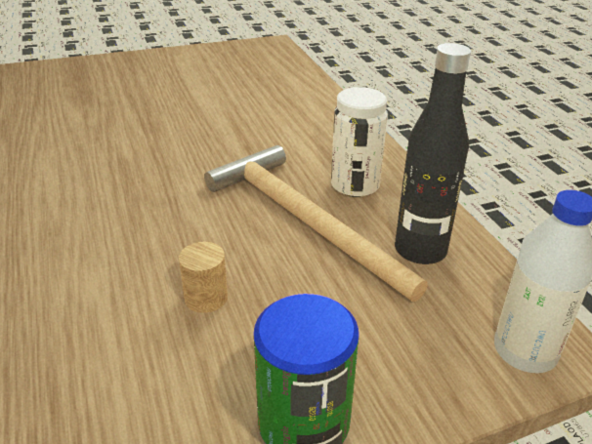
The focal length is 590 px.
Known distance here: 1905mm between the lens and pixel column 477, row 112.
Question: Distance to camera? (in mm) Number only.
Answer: 1905

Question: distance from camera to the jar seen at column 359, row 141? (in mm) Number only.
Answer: 487

